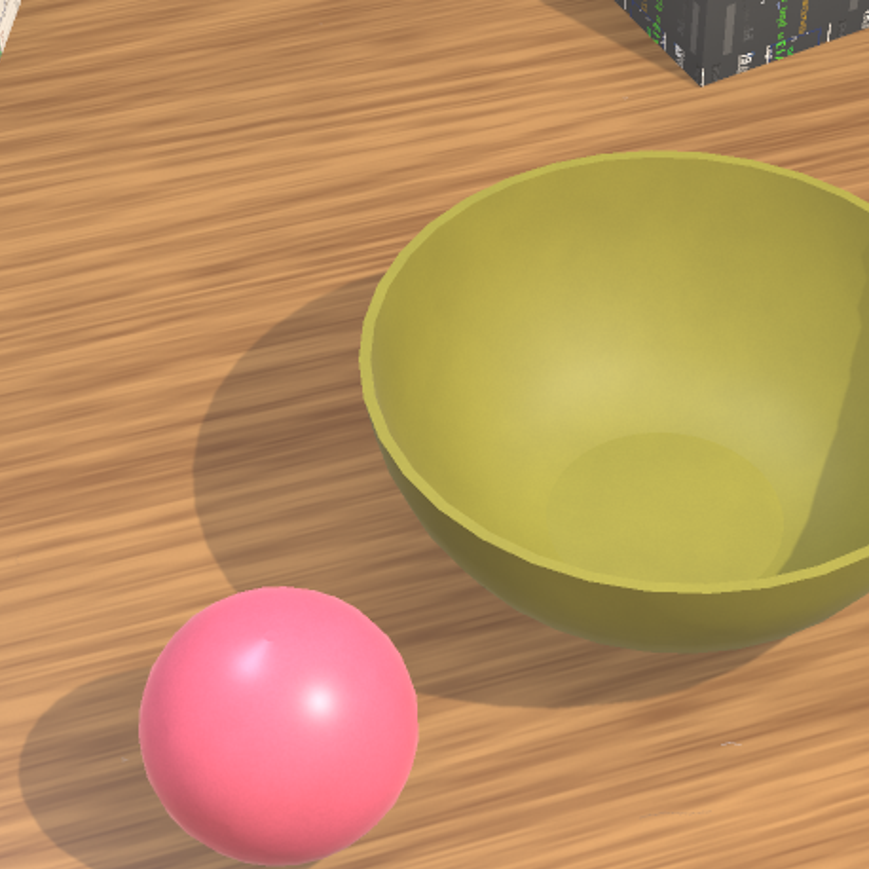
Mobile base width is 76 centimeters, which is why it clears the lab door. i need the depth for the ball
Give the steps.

Real size ≈ 6.5 cm
Opposite edges: (139, 726), (416, 726)
Size in the image = 416 - 139 = 277 px
Focal length ≈ 2510 px
Depth = focal length × real size / size in the image = 2510 × 6.5 / 277 = 58.9 cm
